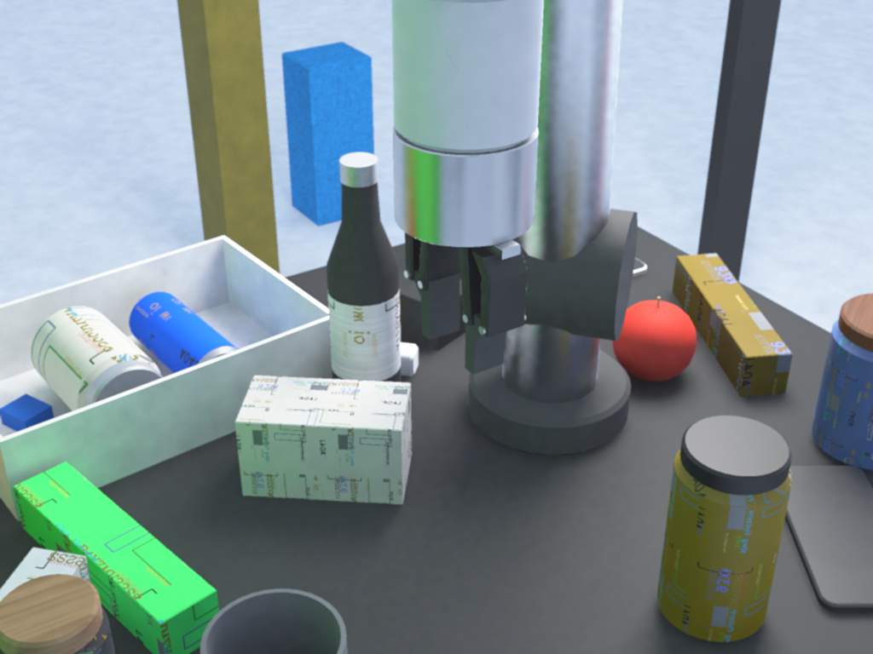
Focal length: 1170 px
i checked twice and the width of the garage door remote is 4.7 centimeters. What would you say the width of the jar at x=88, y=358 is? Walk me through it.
Depth ≈ 98.6 cm
Edges: (56, 392), (121, 333)
Apparent size = √((121 - 56)² + (392 - 333)²) = 88 px
Real size = depth × apparent size / focal length = 98.6 × 88 / 1170 = 7.4 cm
